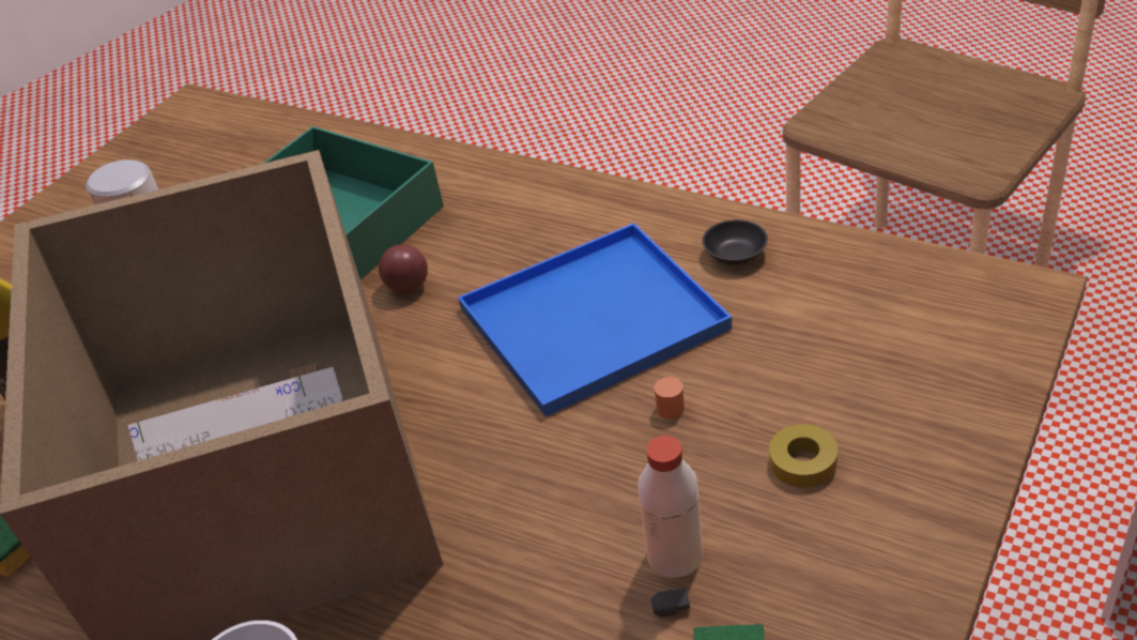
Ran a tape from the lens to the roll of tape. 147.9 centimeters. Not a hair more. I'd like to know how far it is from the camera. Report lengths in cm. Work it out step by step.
Depth = 147.9 cm (as stated)
So the depth is 147.9 cm.
